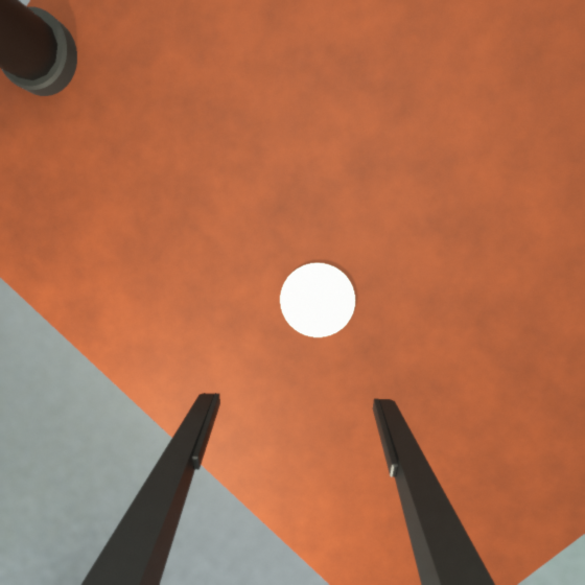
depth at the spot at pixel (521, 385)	0.411 m.
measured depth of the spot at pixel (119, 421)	1.365 m.
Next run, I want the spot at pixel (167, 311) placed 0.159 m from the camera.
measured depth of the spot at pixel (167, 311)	0.448 m.
